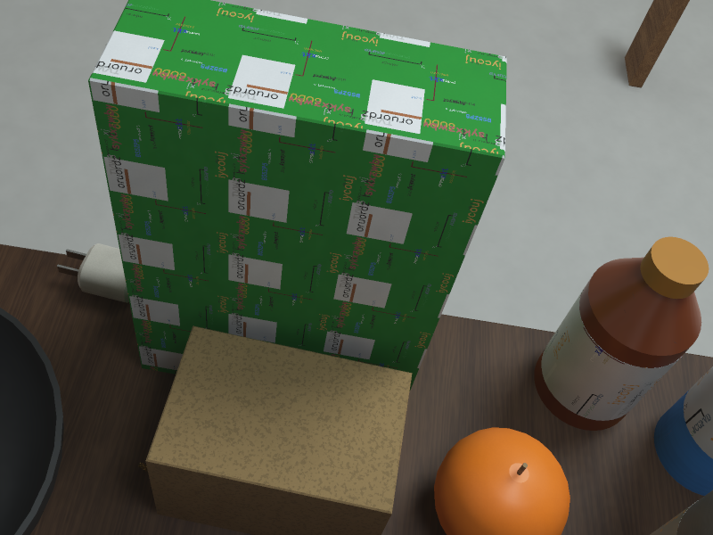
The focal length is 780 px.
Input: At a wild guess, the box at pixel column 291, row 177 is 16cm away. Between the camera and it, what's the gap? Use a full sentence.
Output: The depth of the box at pixel column 291, row 177 is 32.2cm.
